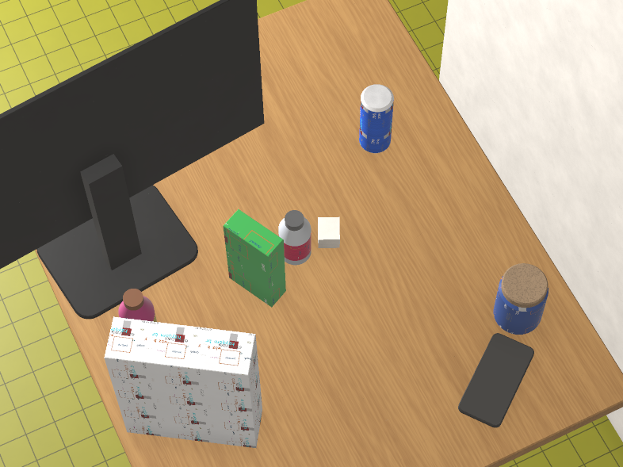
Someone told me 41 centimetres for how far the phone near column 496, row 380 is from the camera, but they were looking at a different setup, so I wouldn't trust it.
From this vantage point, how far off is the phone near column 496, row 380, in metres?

2.34m

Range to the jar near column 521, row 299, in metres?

2.29m

